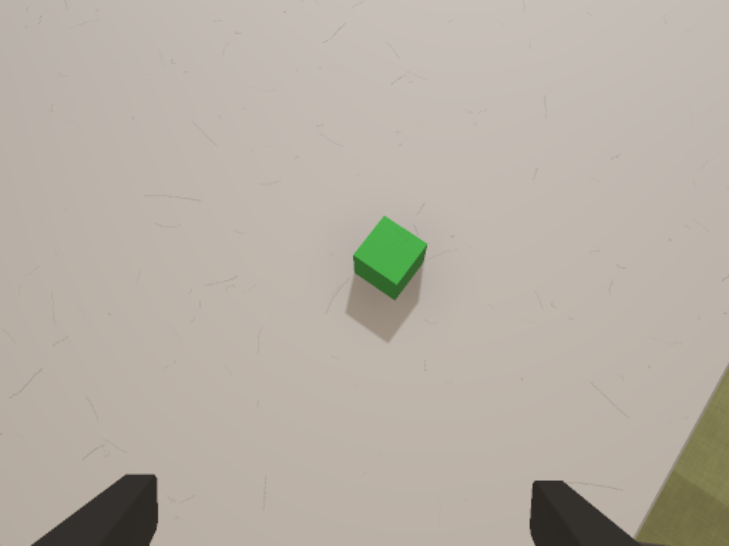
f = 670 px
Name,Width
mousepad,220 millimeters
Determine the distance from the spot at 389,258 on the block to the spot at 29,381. About 219 millimeters.
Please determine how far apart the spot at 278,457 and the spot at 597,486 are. About 175 millimeters.
